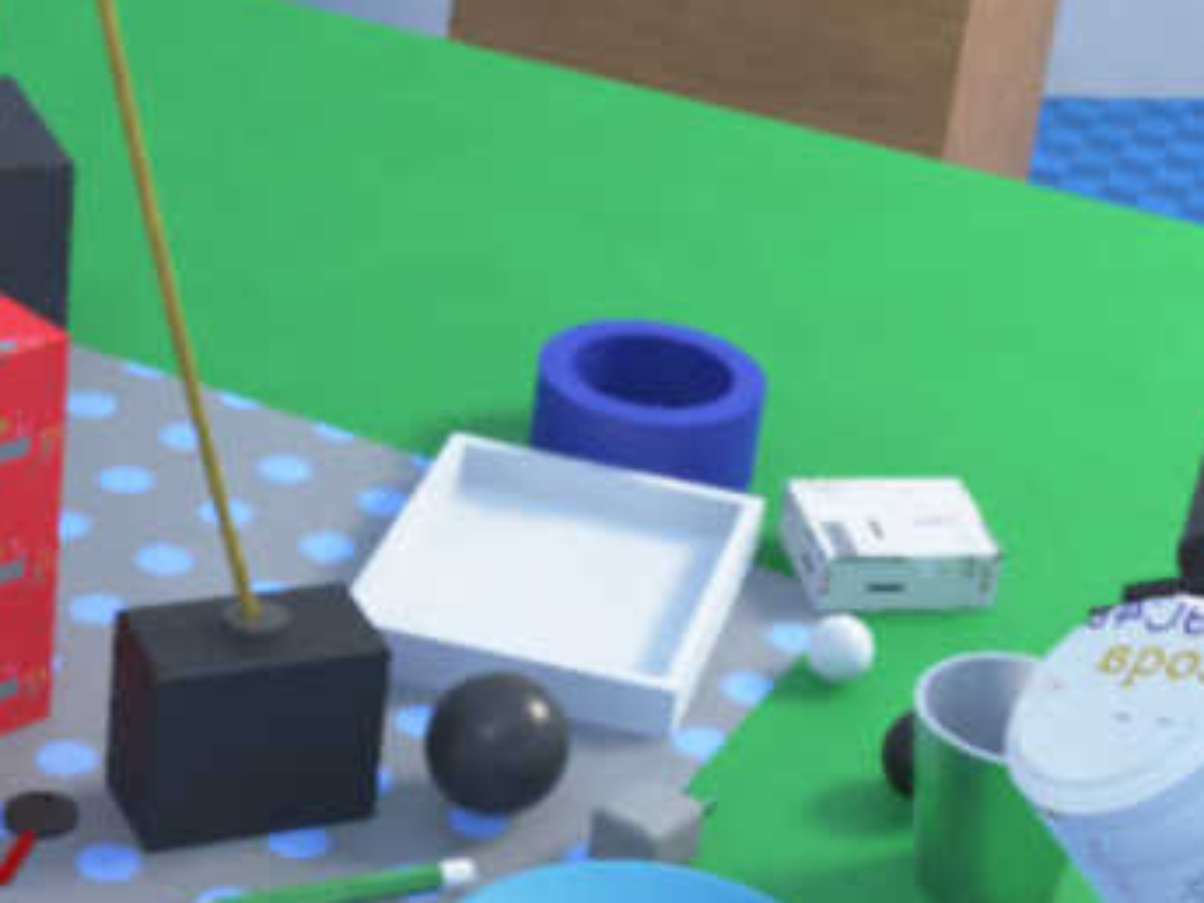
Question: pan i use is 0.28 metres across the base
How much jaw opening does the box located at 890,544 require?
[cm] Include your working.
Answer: Distance ≈ 154.4 cm
Edge pixels: (785, 546), (995, 546)
Span in the image = 995 - 785 = 210 px
Focal length ≈ 3440 px
Real span = distance × span in the image / focal length = 154.4 × 210 / 3440 = 9.4 cm
